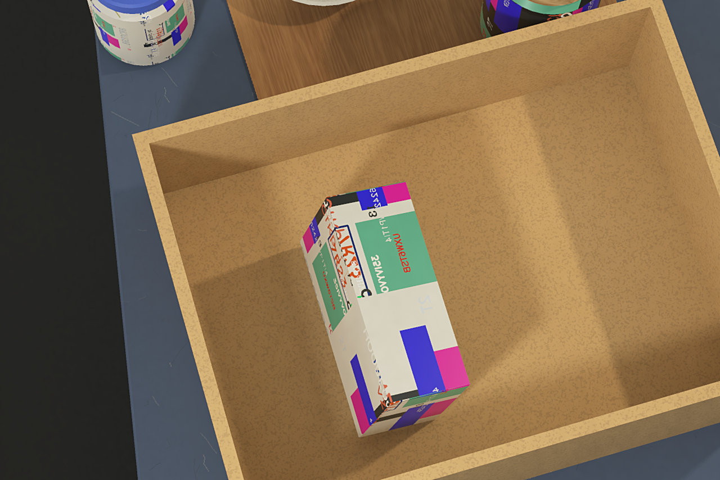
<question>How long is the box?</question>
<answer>0.6 feet</answer>
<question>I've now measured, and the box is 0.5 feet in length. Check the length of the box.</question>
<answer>0.5 feet</answer>
